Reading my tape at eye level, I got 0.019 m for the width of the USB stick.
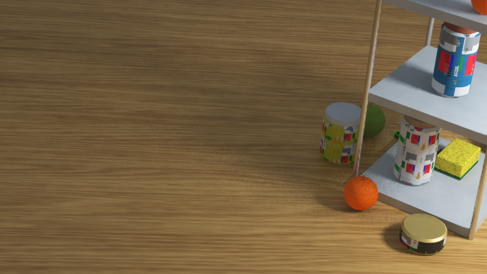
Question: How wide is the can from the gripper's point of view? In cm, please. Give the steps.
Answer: Distance from the camera ≈ 162.6 cm
Opposite edges: (400, 229), (445, 238)
Apparent size = √((445 - 400)² + (238 - 229)²) = 46 px
Focal length ≈ 900 px
True size = distance from the camera · apparent size / focal length = 162.6 · 46 / 900 = 8.3 cm
